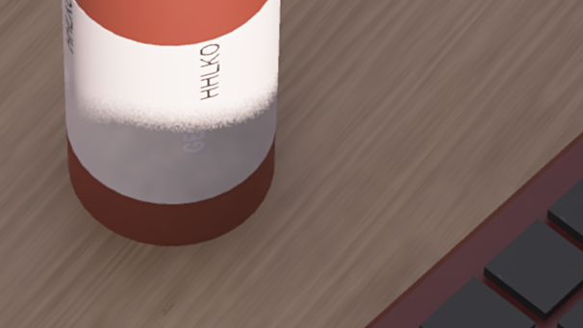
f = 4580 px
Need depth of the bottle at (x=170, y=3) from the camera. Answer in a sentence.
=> Along the camera's viewing axis, the bottle at (x=170, y=3) is 856 mm out.
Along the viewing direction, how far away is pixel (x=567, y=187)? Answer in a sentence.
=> Relative to the camera, pixel (x=567, y=187) sits at a depth of 914 mm.
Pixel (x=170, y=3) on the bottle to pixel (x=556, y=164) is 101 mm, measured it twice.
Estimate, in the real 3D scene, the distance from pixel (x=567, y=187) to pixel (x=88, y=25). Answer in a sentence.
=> Measured in 3D, the distance from pixel (x=567, y=187) to pixel (x=88, y=25) is 107 mm.
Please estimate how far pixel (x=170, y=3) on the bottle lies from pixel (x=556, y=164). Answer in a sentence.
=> Going straight from pixel (x=170, y=3) on the bottle to pixel (x=556, y=164) covers 101 mm.
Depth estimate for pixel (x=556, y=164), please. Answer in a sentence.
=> In camera coordinates, pixel (x=556, y=164) has a depth of 912 mm.
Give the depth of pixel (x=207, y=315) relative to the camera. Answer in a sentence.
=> Pixel (x=207, y=315) sits 907 mm from the camera.
